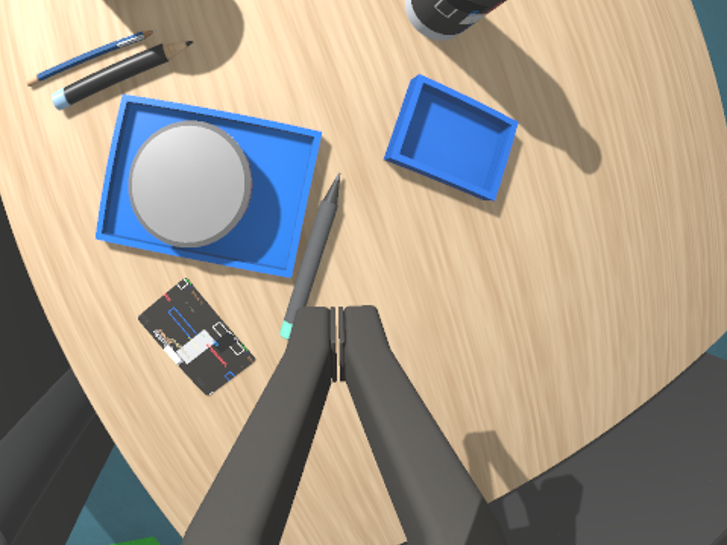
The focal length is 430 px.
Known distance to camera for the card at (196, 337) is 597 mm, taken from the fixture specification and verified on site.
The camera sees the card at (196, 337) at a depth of 597 mm.
